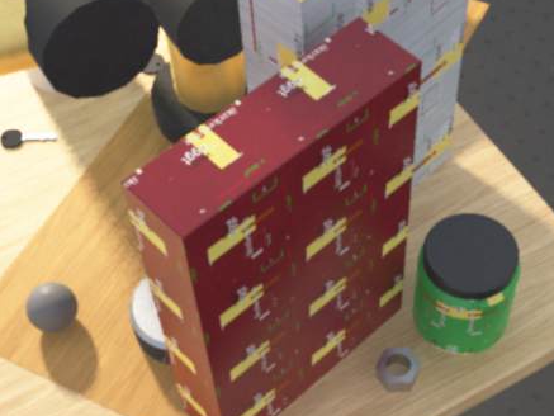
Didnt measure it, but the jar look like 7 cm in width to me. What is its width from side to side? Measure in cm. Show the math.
Depth ≈ 83.6 cm
Opposite edges: (416, 279), (515, 288)
Apparent size = √((515 − 416)² + (288 − 279)²) = 99 px
Focal length ≈ 1070 px
True size = depth × apparent size / focal length = 83.6 × 99 / 1070 = 7.7 cm
